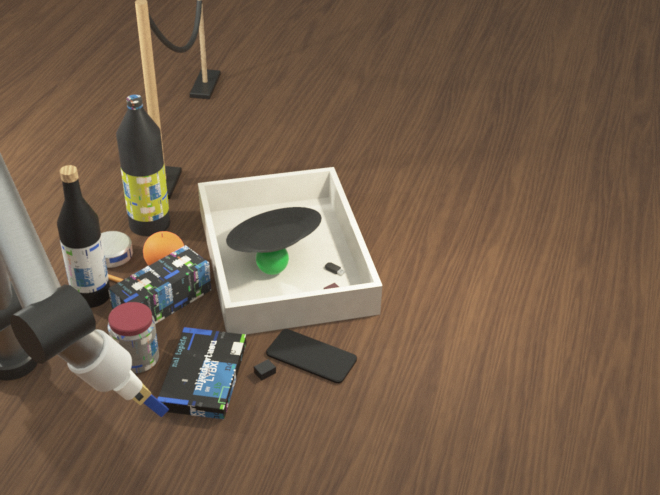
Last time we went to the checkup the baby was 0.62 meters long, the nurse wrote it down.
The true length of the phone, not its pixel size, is 0.16 meters.
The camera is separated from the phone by 1.81 meters.
